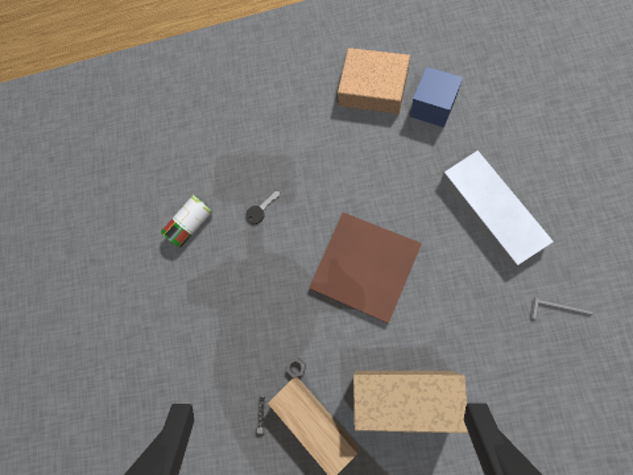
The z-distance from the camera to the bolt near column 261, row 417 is 0.418 m.
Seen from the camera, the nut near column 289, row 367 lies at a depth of 0.423 m.
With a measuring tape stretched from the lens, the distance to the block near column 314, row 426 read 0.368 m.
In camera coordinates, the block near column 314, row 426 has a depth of 0.368 m.
